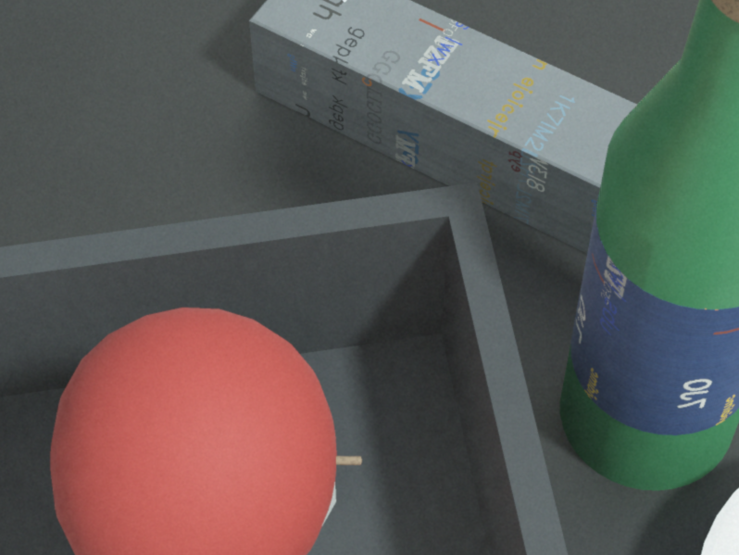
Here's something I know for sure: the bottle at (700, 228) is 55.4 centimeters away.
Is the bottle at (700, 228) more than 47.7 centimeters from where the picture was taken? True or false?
true
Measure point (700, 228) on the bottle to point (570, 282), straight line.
20.8 centimeters
